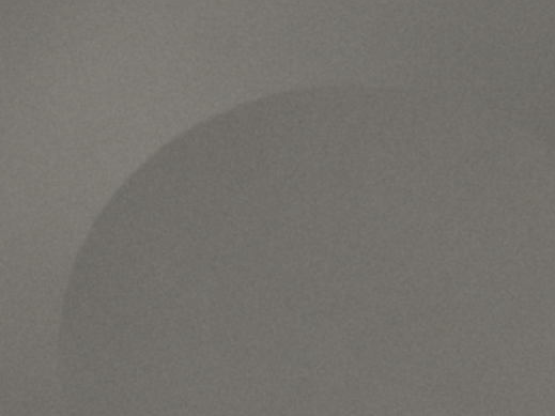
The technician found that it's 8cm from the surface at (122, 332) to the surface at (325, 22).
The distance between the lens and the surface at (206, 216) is 47cm.
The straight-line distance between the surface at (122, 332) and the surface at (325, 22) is 8cm.
